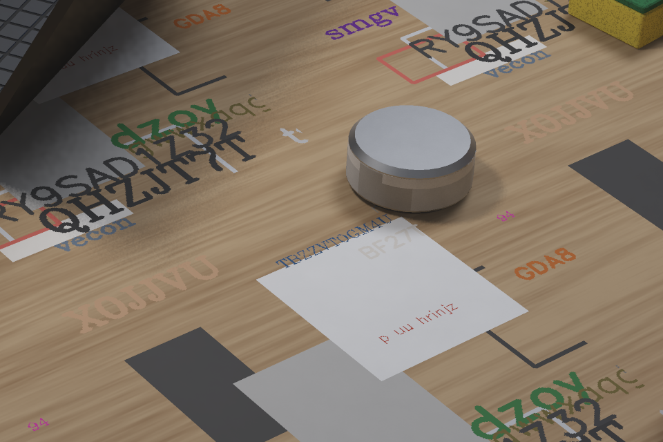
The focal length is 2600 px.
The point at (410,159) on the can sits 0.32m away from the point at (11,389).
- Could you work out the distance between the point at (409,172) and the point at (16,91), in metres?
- I get 0.26m.
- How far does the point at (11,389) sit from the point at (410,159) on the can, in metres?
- I get 0.32m.
